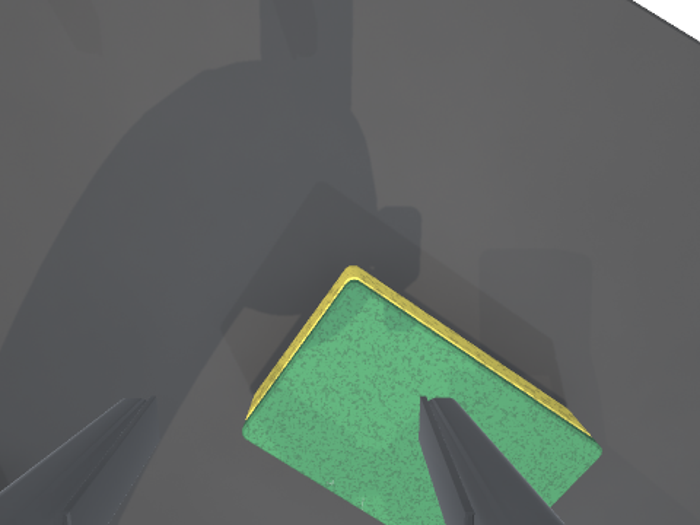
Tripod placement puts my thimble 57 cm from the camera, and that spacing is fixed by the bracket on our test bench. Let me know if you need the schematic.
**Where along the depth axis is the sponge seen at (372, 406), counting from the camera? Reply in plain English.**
I'd say 16.3 cm.

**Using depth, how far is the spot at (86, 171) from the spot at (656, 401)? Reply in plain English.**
roughly 24 cm

